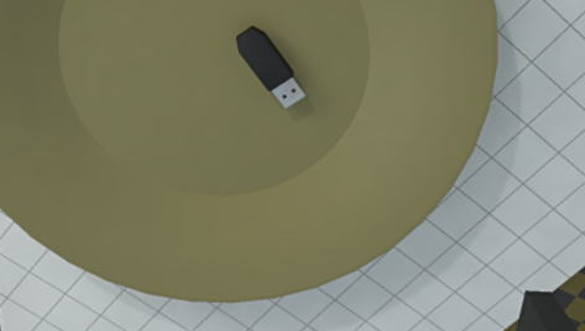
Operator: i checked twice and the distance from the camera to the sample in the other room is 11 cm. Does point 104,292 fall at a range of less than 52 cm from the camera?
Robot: yes
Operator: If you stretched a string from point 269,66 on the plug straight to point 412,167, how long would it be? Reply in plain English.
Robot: Somewhere around 9 cm.
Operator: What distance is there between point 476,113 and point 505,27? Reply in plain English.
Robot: Estimated: 4 cm.
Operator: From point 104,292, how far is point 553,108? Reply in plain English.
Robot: Close to 26 cm.
